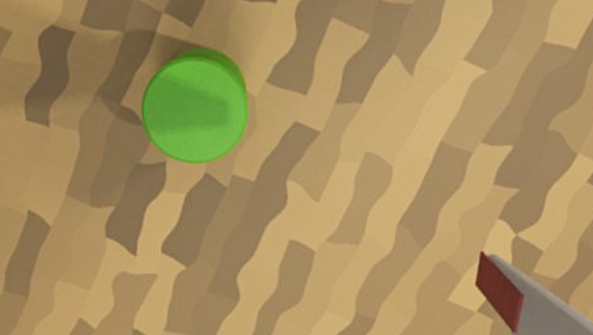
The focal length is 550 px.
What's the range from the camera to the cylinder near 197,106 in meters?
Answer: 0.194 m
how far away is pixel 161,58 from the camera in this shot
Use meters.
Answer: 0.237 m
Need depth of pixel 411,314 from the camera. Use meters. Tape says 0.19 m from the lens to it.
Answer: 0.19 m
